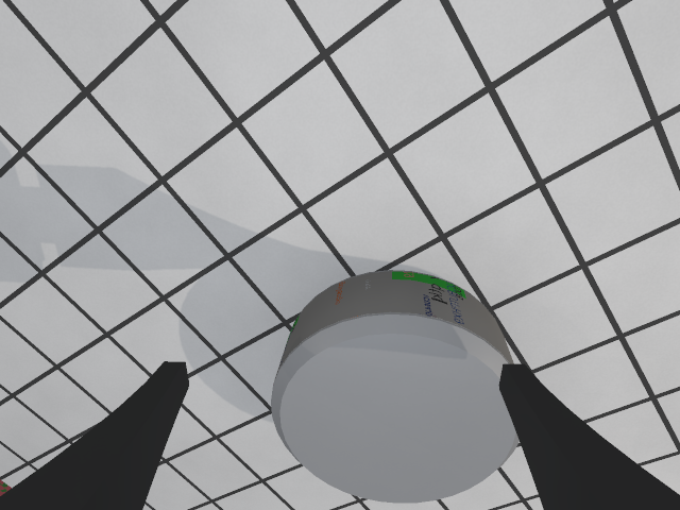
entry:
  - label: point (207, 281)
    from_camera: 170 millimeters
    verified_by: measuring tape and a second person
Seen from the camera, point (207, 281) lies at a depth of 170 millimeters.
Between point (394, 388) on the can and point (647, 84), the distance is 114 millimeters.
